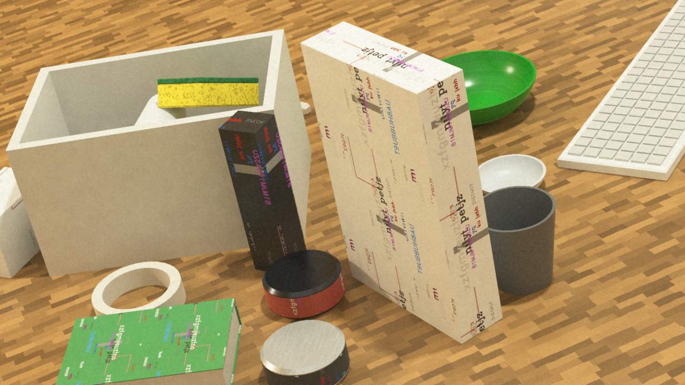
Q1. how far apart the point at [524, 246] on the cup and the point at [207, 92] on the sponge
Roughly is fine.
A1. roughly 41 cm

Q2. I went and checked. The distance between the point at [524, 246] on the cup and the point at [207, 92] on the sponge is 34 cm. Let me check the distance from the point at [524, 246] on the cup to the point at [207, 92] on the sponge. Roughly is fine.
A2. It's 34 cm.

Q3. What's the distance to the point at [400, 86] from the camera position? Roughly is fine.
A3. Depth: 111 cm.

